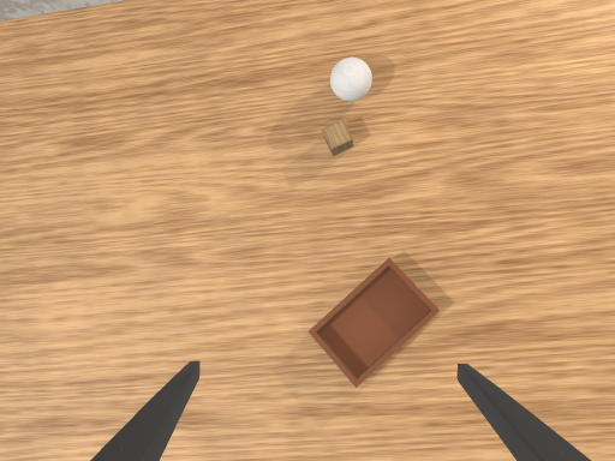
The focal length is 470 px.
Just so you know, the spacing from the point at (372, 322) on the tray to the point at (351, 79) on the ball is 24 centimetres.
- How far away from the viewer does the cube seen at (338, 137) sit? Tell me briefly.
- That's 47.3 centimetres.
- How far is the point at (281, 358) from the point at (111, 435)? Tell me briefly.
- I get 19.2 centimetres.
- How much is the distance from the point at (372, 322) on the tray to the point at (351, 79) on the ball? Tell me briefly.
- That's given as 24 centimetres.
